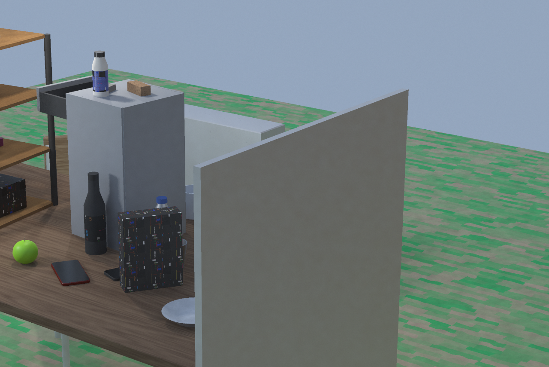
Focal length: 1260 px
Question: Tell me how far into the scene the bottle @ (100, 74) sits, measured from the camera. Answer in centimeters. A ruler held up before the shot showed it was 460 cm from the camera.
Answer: 460 cm

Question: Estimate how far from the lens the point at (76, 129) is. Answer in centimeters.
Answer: 468 cm

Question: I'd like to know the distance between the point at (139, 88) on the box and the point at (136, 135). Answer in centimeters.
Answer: 19 cm

